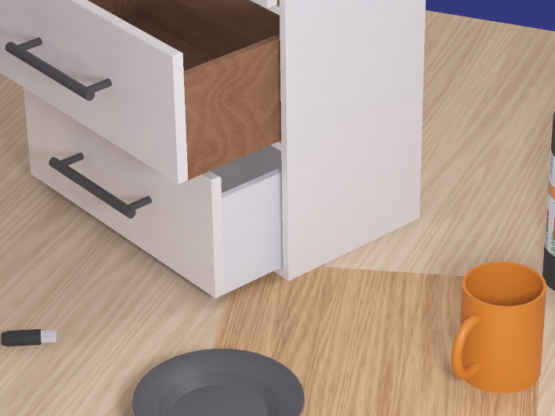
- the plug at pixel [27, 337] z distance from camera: 197 cm
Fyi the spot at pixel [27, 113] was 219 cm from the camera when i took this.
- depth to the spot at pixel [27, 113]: 219 cm
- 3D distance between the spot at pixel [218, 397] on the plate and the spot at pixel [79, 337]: 18 cm
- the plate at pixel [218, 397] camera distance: 189 cm
